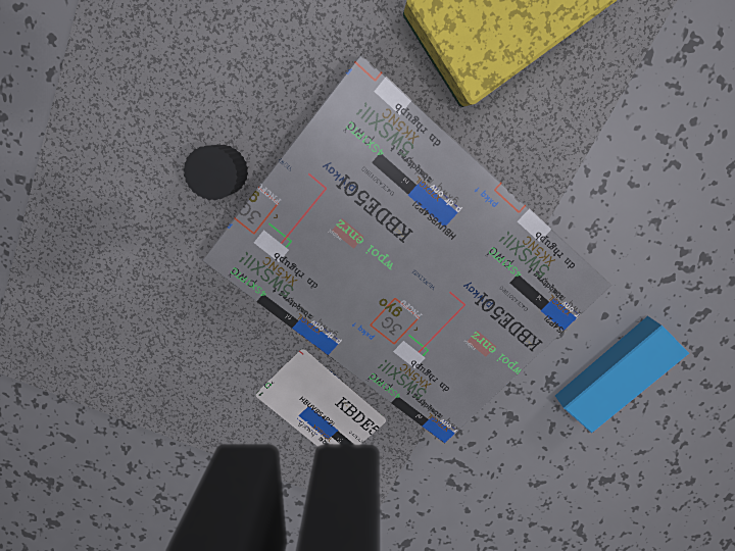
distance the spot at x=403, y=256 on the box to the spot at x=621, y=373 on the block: 17.5 centimeters
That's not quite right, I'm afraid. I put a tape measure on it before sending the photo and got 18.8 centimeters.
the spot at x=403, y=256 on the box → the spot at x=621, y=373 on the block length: 18.8 centimeters
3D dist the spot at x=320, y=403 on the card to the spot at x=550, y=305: 19.1 centimeters
